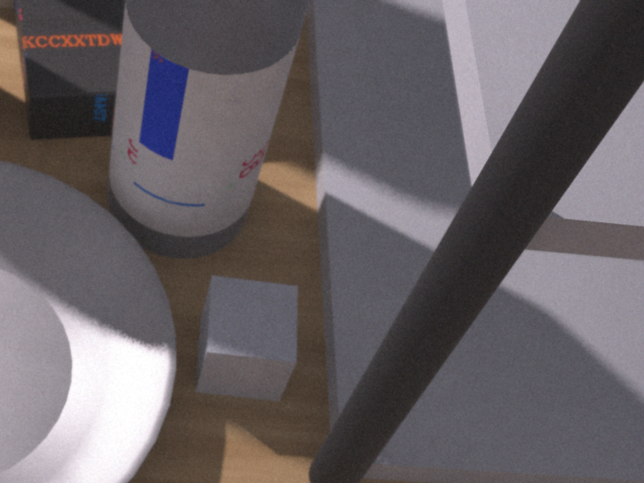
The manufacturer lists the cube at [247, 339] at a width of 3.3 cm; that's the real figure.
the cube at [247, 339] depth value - 34.6 cm
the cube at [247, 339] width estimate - 3.3 cm
